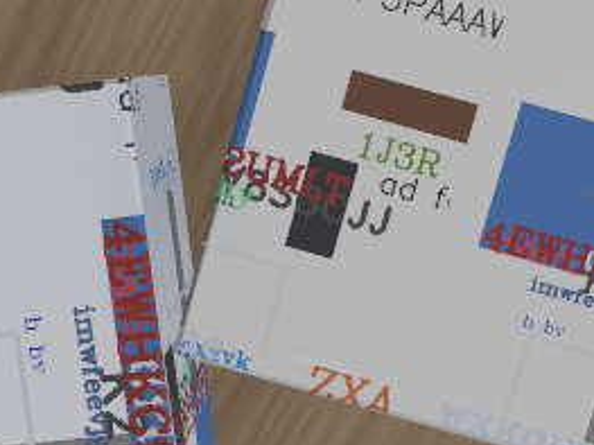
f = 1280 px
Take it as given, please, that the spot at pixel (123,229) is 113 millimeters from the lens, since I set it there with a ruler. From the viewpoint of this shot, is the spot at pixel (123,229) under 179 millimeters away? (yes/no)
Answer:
Yes.
